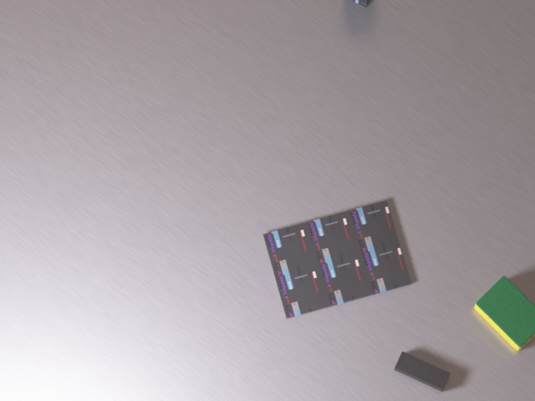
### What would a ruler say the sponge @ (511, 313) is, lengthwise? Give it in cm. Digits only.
10

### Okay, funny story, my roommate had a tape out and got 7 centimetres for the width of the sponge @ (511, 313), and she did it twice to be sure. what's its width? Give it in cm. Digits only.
7

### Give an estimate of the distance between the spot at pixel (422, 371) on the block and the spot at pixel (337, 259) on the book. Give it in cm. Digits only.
23

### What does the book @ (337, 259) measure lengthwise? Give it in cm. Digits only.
21

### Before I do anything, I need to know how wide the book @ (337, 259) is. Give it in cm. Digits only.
14

